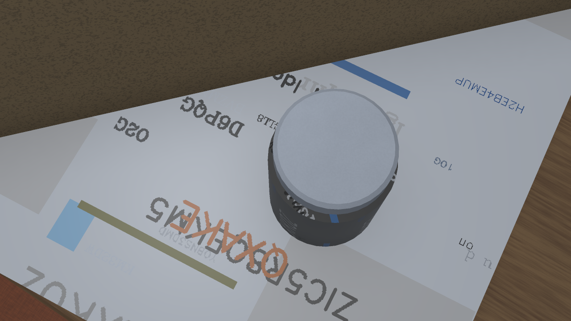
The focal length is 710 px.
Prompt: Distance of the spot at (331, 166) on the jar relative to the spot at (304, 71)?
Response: 0.128 m

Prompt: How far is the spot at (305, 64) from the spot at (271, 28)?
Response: 0.061 m

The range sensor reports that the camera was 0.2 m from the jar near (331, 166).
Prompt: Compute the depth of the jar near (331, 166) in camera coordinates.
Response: 0.2 m

